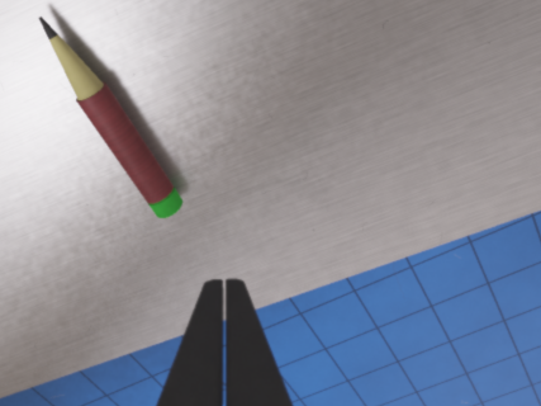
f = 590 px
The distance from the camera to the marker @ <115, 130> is 23.4 centimetres.
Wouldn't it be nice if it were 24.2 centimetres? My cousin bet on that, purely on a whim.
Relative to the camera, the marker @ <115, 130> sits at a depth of 23.4 centimetres.
